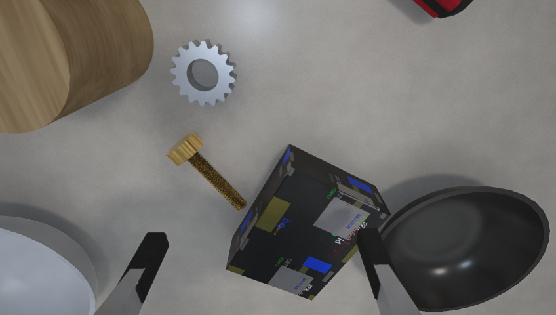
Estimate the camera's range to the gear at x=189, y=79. Roughly 13.6 cm
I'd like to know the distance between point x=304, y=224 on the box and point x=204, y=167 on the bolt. Roughly 6.3 cm
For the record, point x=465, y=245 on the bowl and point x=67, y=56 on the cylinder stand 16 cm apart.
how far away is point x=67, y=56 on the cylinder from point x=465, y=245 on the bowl 16 cm
